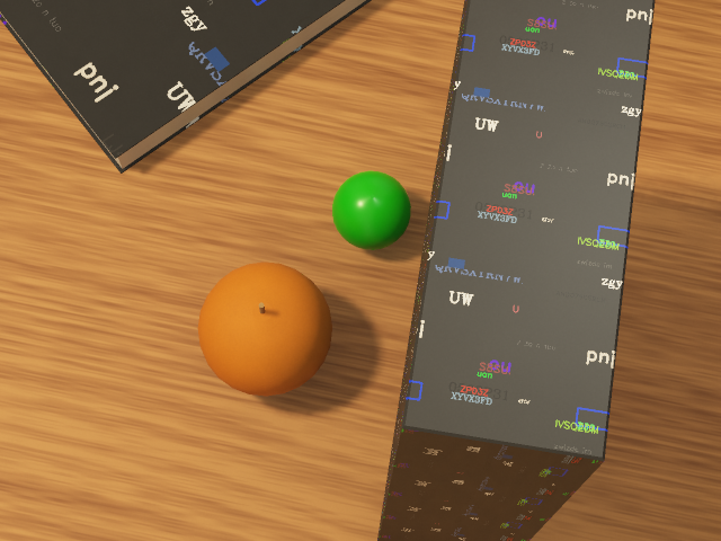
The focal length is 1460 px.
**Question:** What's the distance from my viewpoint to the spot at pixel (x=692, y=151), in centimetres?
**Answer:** 77.1 centimetres

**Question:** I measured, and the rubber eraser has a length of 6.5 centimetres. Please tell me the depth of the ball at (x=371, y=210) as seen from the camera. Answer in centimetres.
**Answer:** 71.6 centimetres

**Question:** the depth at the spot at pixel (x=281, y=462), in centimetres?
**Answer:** 71.6 centimetres

